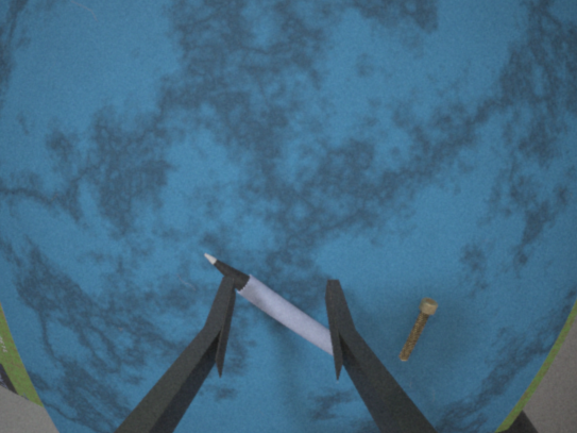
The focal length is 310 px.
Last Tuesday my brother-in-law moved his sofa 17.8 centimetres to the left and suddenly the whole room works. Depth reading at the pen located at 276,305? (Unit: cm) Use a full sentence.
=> The camera sees the pen located at 276,305 at a depth of 13.6 centimetres.
